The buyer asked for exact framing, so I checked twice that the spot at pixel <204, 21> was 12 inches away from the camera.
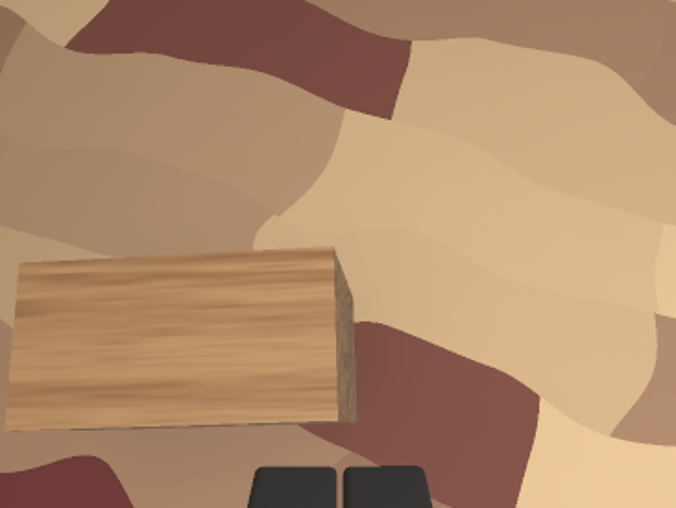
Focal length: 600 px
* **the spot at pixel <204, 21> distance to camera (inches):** 12
